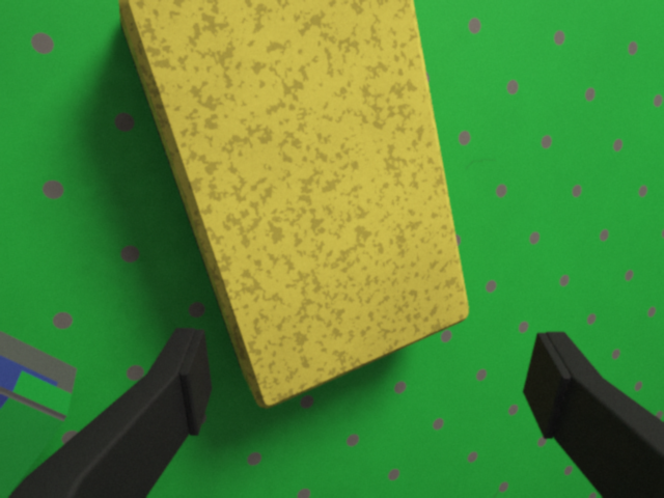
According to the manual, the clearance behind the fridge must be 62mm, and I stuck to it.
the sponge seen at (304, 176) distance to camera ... 131mm
